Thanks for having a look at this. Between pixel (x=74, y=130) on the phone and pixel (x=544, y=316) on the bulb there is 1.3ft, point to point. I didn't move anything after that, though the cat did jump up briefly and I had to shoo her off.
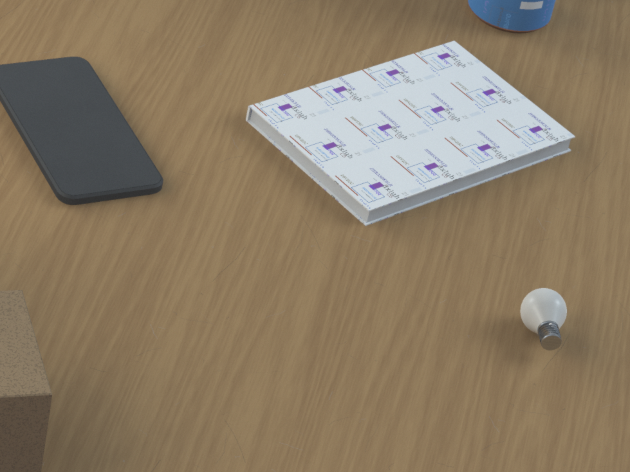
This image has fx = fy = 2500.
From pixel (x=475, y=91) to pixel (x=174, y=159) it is 0.9ft.
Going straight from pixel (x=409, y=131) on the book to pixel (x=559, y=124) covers 0.4ft.
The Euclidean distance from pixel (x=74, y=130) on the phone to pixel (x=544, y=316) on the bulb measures 1.3ft.
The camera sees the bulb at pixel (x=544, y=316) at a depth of 6ft.
